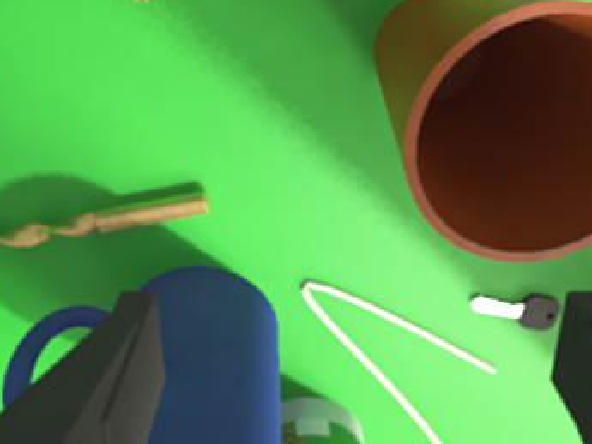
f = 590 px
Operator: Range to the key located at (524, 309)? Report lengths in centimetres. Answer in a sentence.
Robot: The camera is separated from the key located at (524, 309) by 31.1 centimetres.
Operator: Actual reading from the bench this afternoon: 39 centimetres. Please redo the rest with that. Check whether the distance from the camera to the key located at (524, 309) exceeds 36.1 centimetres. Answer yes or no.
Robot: Yes
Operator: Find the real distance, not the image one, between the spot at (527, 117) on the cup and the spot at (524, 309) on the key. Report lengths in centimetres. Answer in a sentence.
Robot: The segment joining the spot at (527, 117) on the cup and the spot at (524, 309) on the key has a length of 17 centimetres.
